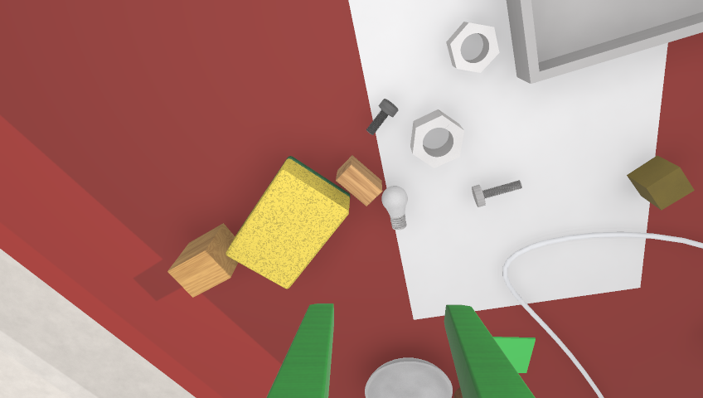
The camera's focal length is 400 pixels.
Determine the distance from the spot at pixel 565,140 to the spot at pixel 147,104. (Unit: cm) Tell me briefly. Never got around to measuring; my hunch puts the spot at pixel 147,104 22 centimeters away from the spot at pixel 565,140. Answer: Somewhere around 35.6 cm.
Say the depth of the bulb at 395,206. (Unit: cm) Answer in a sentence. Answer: It's 34.2 cm away.
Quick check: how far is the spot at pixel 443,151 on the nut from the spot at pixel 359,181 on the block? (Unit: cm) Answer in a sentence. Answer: I'd say 7.5 cm.
